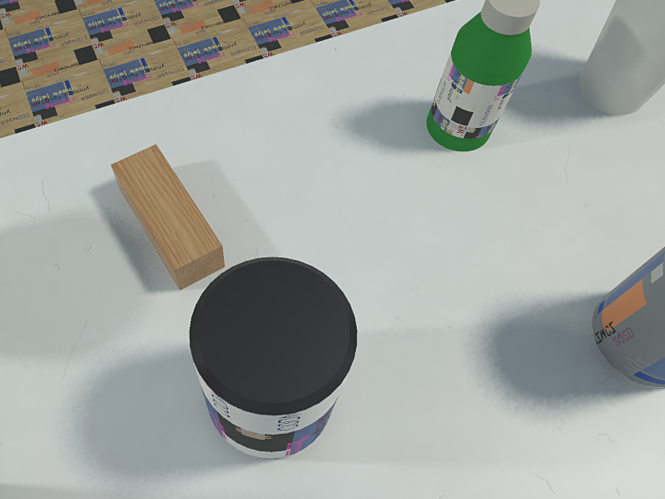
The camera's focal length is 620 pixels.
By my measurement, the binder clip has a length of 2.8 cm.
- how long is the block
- 9.5 cm
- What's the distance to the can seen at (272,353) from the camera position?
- 26.3 cm
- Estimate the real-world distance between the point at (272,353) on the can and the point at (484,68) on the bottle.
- 23.7 cm
